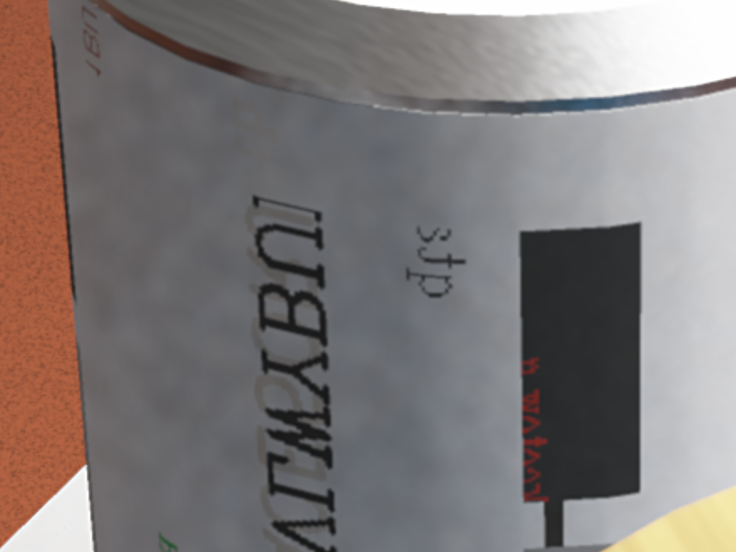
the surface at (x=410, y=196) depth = 262mm.
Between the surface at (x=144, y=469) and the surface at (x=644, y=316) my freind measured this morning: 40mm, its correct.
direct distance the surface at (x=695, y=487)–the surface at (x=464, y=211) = 26mm.
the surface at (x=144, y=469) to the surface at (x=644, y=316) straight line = 40mm.
